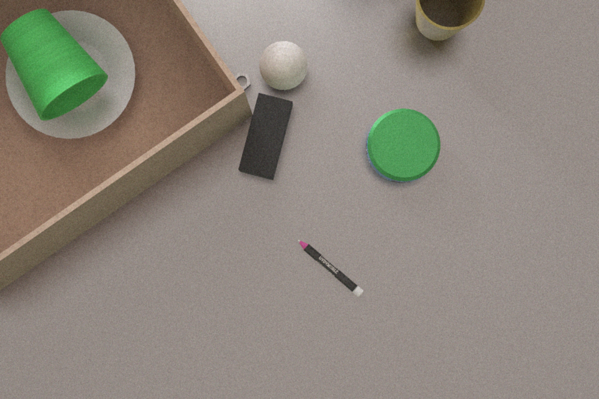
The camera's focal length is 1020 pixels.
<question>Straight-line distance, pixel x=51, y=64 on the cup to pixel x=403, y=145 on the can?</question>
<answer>It comes to 40.7 centimetres.</answer>
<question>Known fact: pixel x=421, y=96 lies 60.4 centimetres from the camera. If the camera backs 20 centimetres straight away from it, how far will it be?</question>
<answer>That comes to 80.4 centimetres.</answer>
